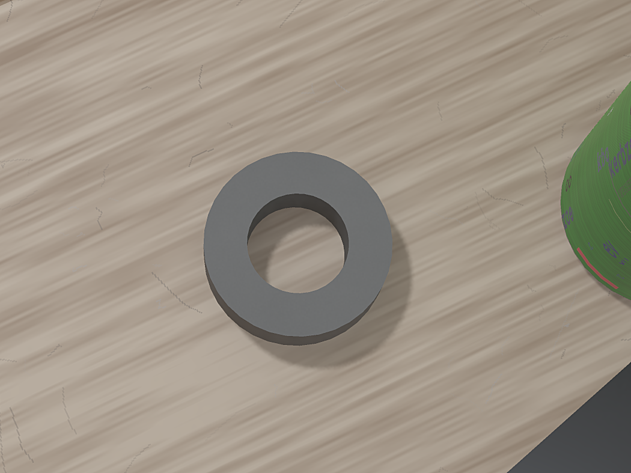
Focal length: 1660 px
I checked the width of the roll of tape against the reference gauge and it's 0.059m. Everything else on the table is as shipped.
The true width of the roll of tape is 0.059m.
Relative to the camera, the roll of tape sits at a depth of 0.526m.
